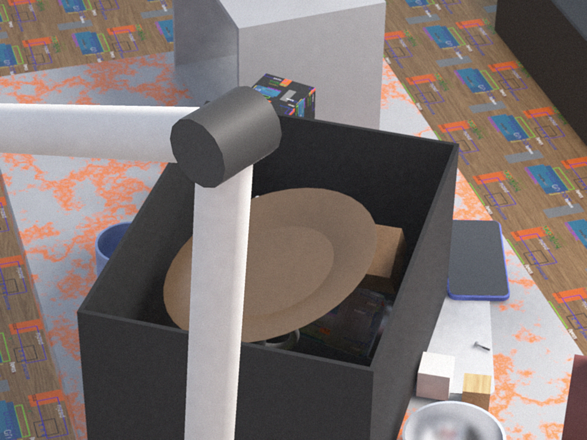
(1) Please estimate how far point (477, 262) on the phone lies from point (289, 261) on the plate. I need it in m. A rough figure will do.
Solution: Point (477, 262) on the phone and point (289, 261) on the plate are 0.4 m apart.
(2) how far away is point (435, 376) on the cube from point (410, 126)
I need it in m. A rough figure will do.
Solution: The Euclidean distance from point (435, 376) on the cube to point (410, 126) measures 0.6 m.
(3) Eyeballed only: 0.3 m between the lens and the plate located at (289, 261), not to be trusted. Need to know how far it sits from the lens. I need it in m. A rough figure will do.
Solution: The camera is separated from the plate located at (289, 261) by 1.8 m.
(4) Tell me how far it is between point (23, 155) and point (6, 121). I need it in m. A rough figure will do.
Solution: Point (23, 155) and point (6, 121) are 0.9 m apart.
